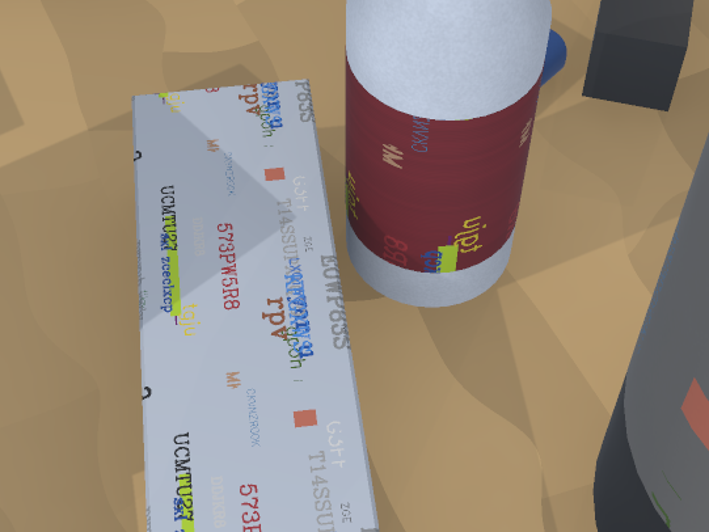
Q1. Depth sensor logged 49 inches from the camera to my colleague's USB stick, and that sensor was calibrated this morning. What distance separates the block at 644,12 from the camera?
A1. ~13.4 inches

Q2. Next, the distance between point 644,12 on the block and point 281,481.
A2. ~6.8 inches

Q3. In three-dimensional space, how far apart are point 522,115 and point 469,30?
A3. ~1.2 inches

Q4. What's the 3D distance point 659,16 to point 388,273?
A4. ~4.2 inches

